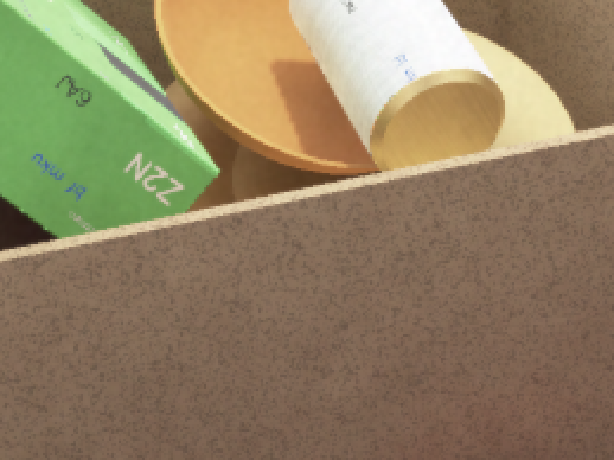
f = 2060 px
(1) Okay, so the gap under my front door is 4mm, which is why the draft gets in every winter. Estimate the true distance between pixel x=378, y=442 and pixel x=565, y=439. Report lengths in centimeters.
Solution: approx. 9.6 cm
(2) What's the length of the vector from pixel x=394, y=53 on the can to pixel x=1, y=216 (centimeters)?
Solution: approx. 22.1 cm
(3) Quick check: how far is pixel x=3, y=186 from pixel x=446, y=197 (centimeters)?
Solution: approx. 17.8 cm
